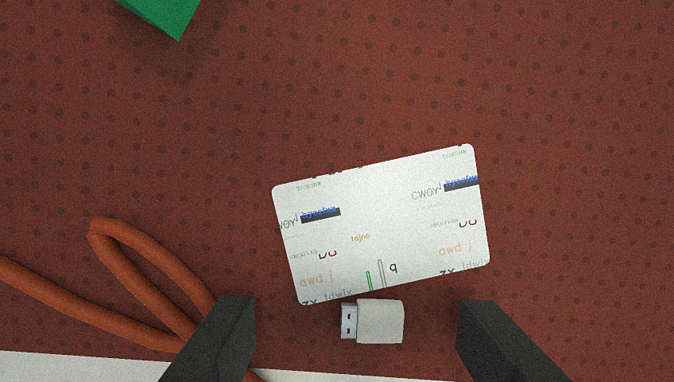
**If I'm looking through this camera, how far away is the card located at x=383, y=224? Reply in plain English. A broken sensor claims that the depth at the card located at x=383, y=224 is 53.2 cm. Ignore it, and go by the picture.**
11.5 cm, roughly.

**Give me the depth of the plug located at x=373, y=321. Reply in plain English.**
11.1 cm, roughly.

